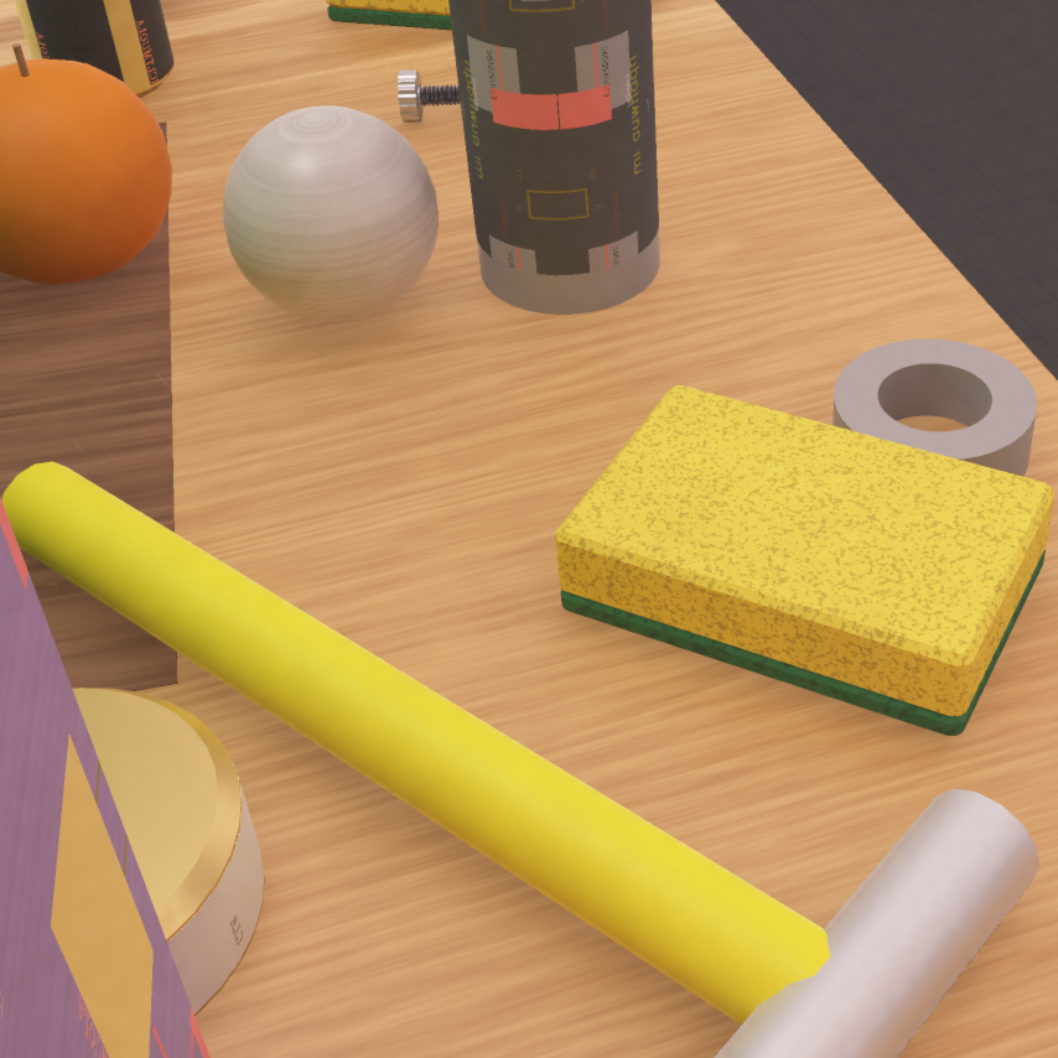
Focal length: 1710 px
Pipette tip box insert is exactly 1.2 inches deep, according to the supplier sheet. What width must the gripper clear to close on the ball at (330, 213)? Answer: 2.5 inches
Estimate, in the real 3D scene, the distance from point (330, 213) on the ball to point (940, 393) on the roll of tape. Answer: 7.4 inches
